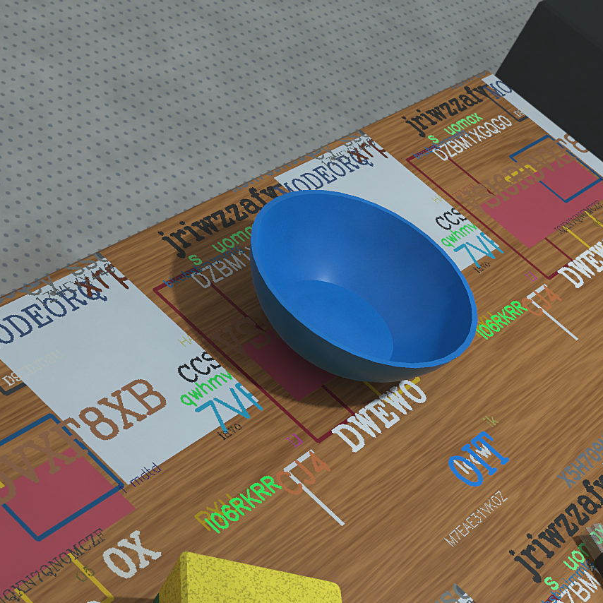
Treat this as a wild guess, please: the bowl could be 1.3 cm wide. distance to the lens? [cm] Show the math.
Actual size ≈ 11.7 cm
Endpoints: (251, 237), (468, 345)
Size in the image = √((468 - 251)² + (345 - 237)²) = 242 px
Focal length ≈ 1580 px
Depth = focal length · actual size / size in the image = 1580 · 11.7 / 242 = 76.4 cm
